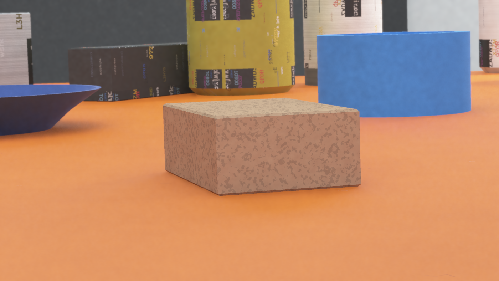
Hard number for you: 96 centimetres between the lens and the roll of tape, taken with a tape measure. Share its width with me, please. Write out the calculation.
Distance from the camera = 96.0 cm (given)
Endpoints: (393, 32), (395, 117)
Size in pixels = √((395 - 393)² + (117 - 32)²) = 85 px
Focal length ≈ 1300 px
Actual size = distance from the camera · size in pixels / focal length = 96.0 · 85 / 1300 = 6.3 cm
